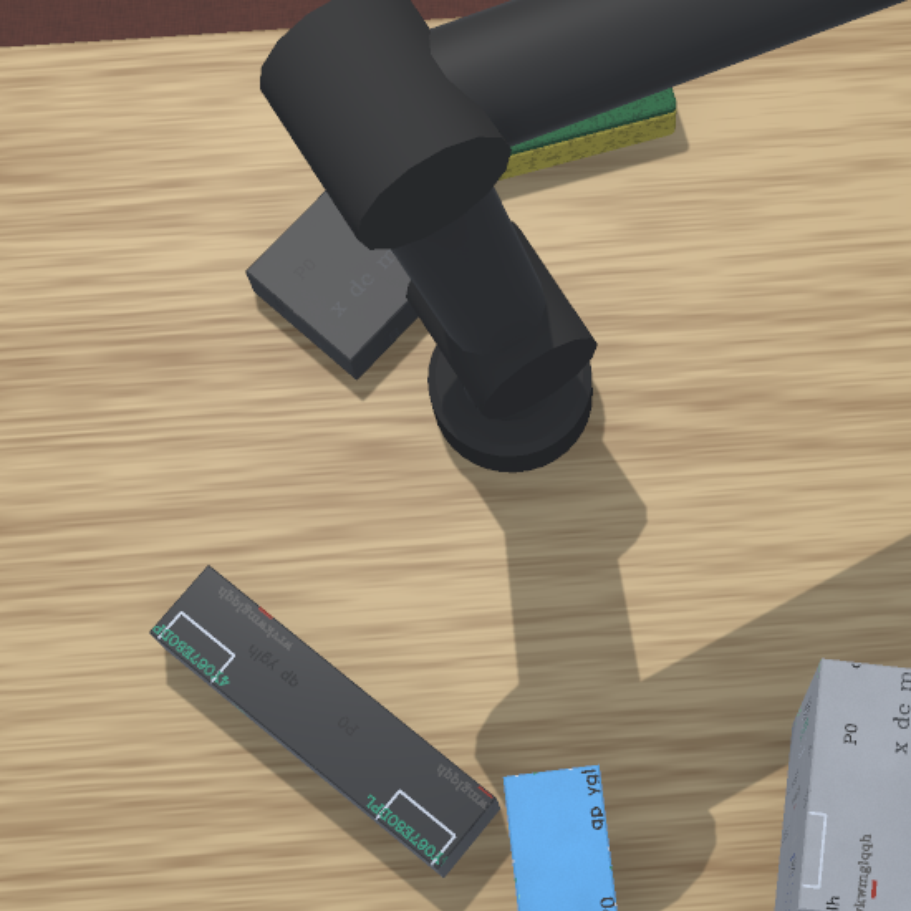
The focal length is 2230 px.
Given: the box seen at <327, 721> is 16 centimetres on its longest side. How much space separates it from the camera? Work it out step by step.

Actual size ≈ 16.0 cm (as stated)
Edges: (178, 599), (473, 840)
Apparent size = √((473 - 178)² + (840 - 599)²) = 381 px
Distance from the camera = focal length · actual size / apparent size = 2230 · 16.0 / 381 = 93.6 cm
